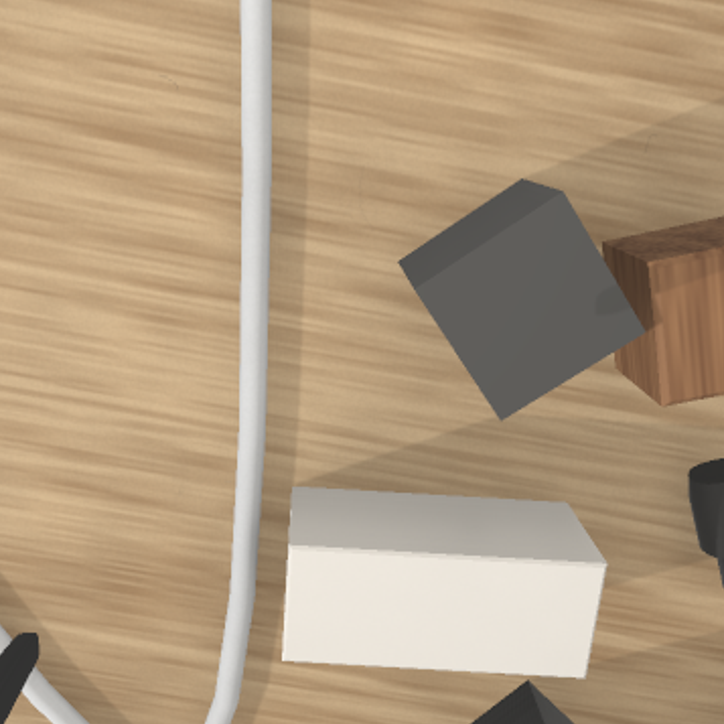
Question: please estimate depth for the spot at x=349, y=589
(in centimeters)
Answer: 18.1cm

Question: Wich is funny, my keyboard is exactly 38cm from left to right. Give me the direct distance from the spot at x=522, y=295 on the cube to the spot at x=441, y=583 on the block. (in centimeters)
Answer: 6.3cm

